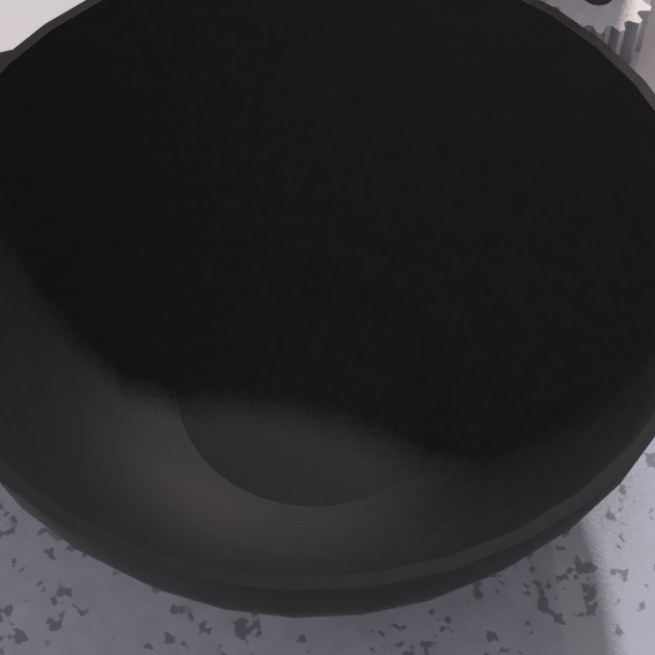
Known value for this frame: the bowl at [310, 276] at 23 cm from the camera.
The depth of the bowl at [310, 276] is 23 cm.
